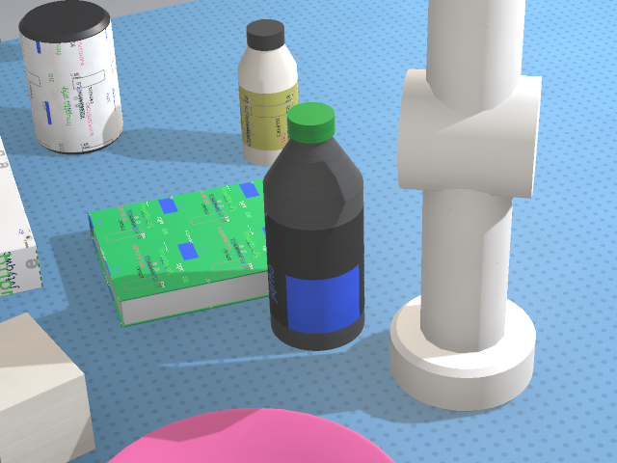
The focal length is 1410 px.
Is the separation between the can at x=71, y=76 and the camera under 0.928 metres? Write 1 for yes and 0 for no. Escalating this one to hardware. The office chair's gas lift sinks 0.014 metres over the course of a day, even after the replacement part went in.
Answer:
0
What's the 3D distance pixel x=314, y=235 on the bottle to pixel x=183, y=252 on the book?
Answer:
0.148 metres
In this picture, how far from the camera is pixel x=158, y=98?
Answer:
1.255 metres
